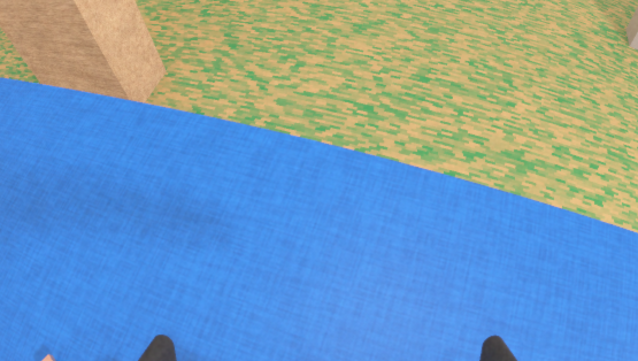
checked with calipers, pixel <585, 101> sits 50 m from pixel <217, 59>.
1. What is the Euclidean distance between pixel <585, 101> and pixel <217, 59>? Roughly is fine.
It looks closer to 50 in, so I'd double-check that 50 m.
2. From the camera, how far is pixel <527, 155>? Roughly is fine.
47 in
